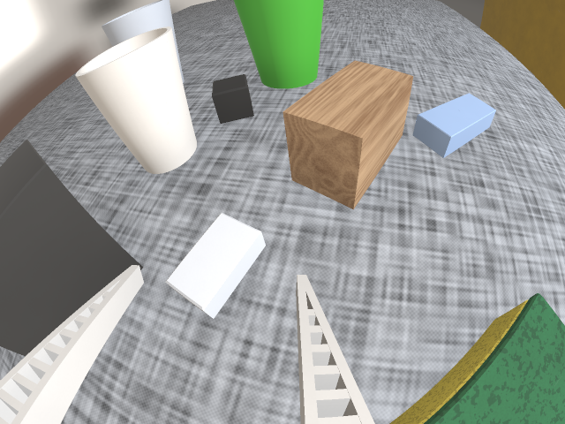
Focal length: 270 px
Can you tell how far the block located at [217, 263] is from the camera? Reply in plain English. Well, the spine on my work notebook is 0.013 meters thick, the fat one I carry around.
0.119 meters, roughly.

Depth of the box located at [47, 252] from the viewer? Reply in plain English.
About 0.083 meters from the camera.

